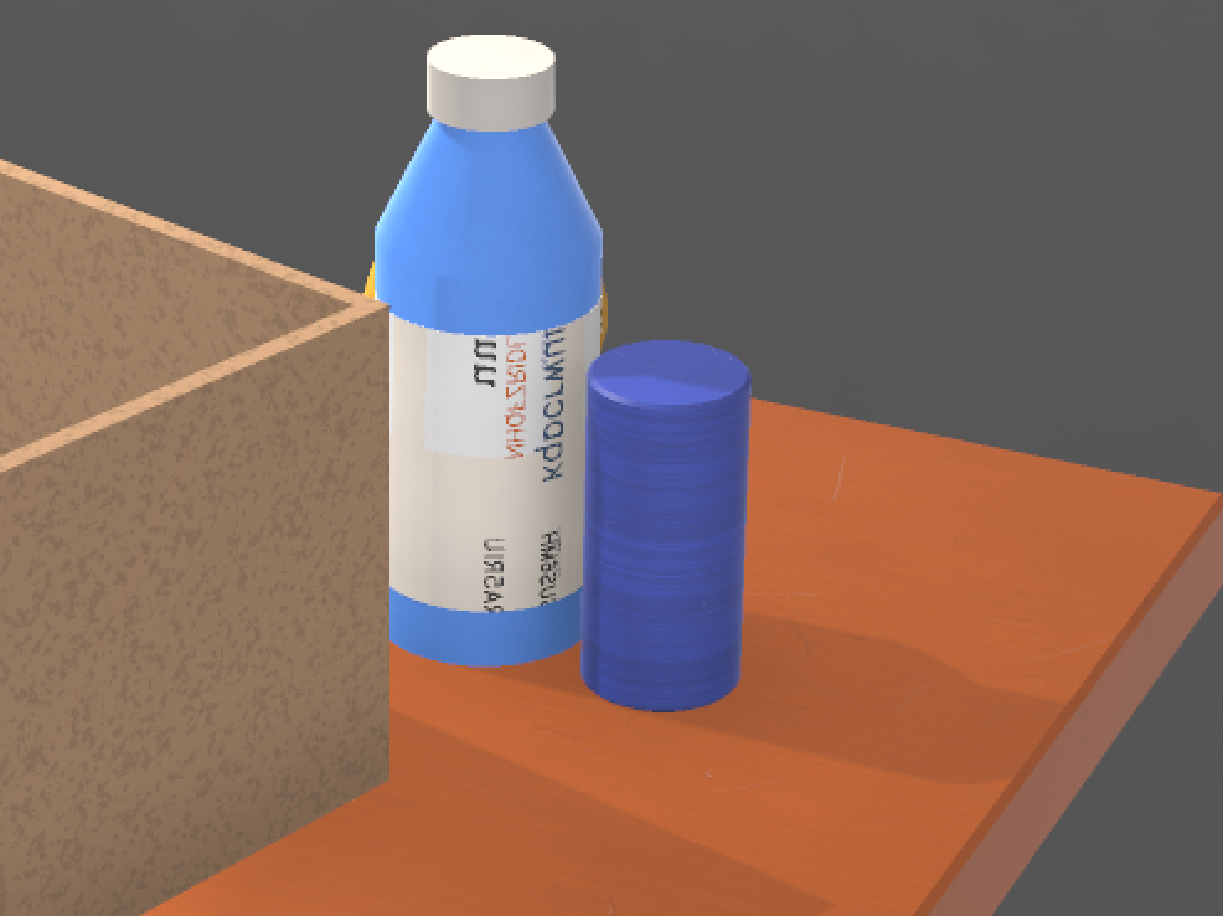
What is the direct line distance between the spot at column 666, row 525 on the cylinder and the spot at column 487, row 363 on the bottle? 57mm.
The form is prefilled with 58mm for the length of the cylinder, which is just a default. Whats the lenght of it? 88mm.
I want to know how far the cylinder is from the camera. 1054mm.
